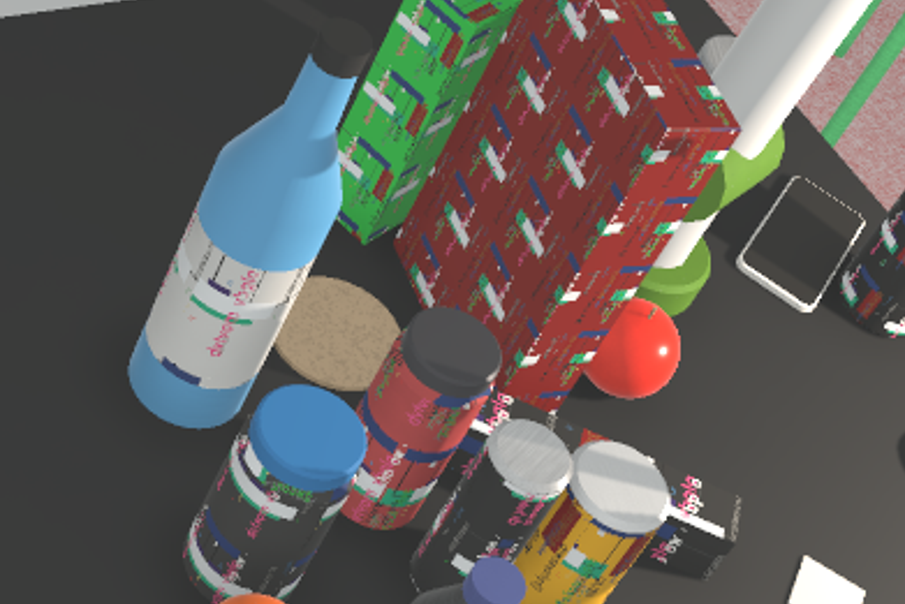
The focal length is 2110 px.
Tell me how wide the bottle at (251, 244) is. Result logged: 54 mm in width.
It's 54 mm, as stated.
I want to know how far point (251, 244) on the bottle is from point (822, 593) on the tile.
It comes to 352 mm.
